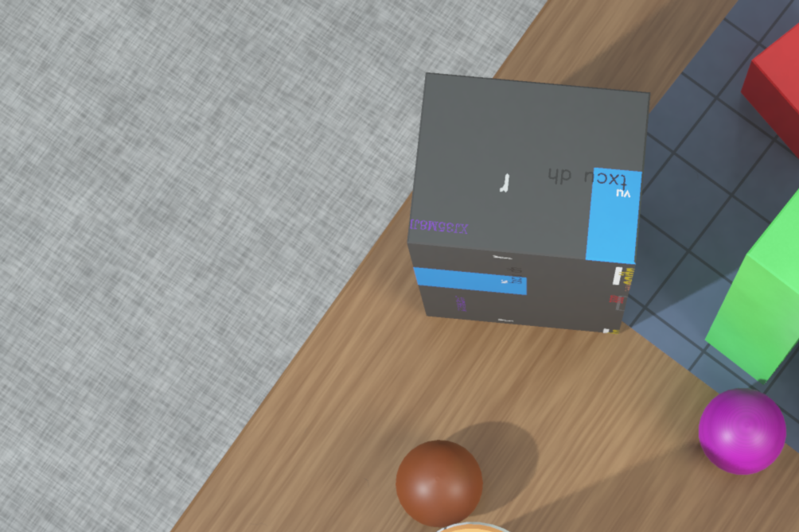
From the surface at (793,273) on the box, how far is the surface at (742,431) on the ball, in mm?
roughly 151 mm
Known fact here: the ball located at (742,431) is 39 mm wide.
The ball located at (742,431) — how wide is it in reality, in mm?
39 mm
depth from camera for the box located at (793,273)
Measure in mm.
roughly 753 mm
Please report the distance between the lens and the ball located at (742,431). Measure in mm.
roughly 887 mm
